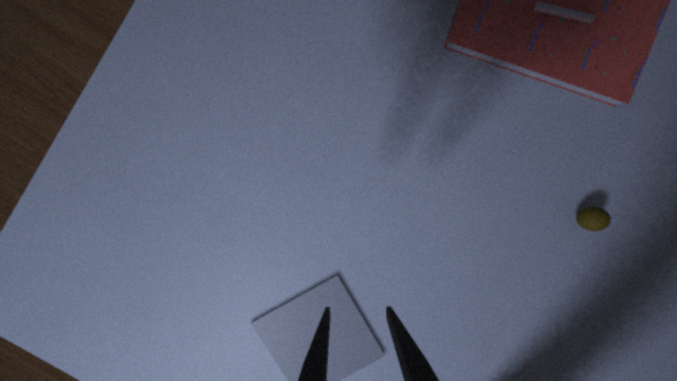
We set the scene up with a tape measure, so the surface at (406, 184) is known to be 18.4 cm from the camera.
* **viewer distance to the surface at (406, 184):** 18.4 cm
